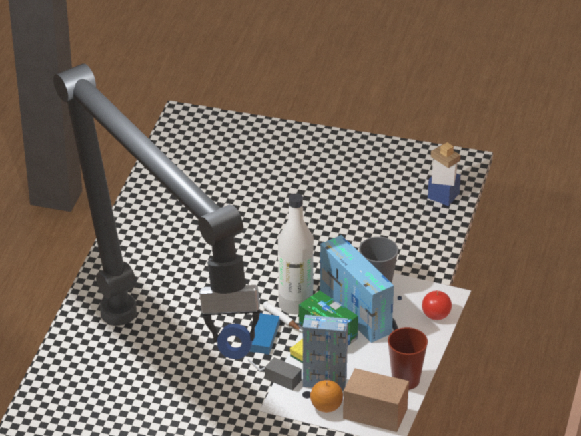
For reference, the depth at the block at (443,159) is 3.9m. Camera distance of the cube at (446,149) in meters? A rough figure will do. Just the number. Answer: 3.9
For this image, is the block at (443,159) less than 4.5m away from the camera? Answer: Yes.
